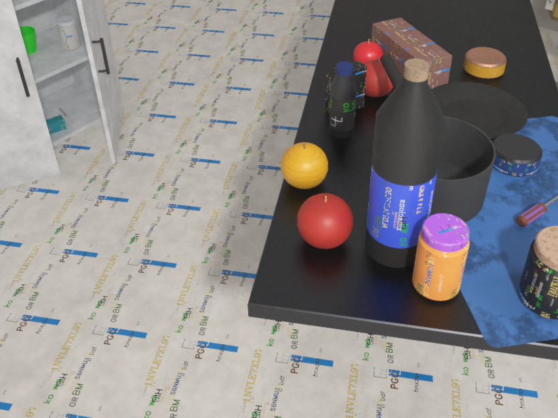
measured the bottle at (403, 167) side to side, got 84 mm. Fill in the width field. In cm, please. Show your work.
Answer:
Actual size ≈ 8.4 cm (from the question)
Answer: 8.4 cm
